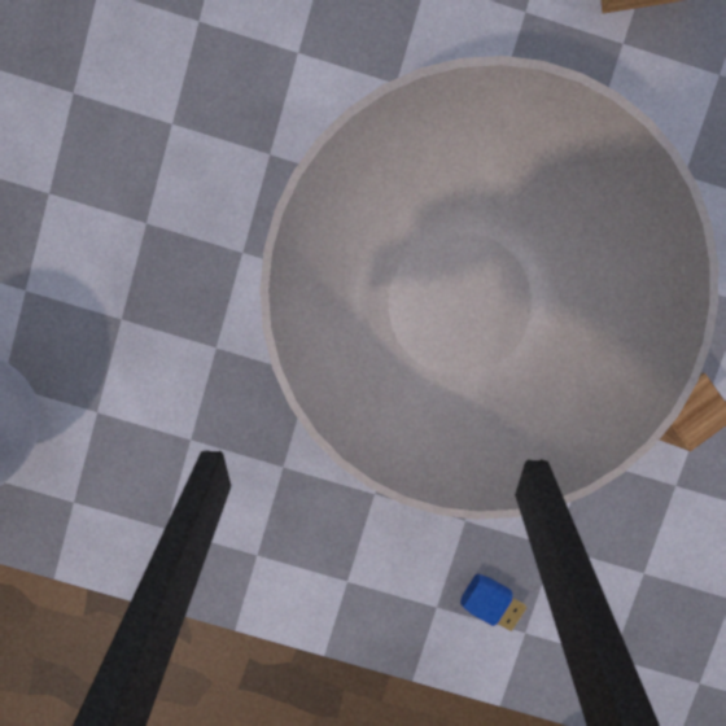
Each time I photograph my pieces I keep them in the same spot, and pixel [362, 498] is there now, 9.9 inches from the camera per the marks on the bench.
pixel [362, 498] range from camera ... 9.9 inches
